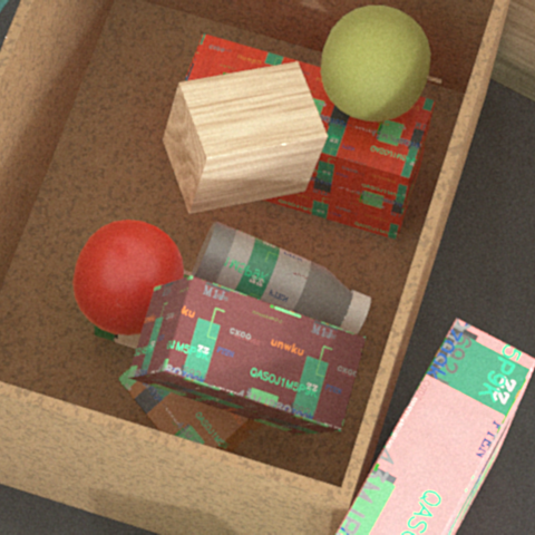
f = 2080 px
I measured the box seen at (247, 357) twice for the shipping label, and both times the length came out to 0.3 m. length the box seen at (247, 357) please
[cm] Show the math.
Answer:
True size = 30.0 cm (given)
Answer: 30.0 cm
